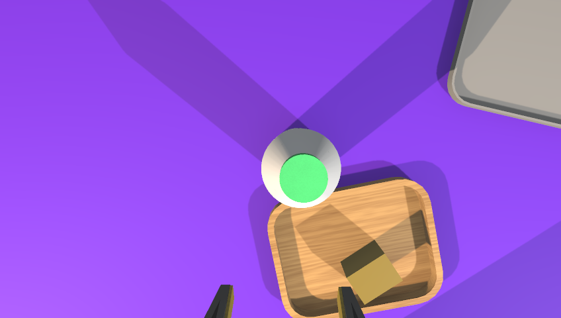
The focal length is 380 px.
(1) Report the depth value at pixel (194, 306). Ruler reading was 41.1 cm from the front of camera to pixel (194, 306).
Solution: 41.1 cm
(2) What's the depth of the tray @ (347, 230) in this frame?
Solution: 39.7 cm
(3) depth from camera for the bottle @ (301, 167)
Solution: 22 cm
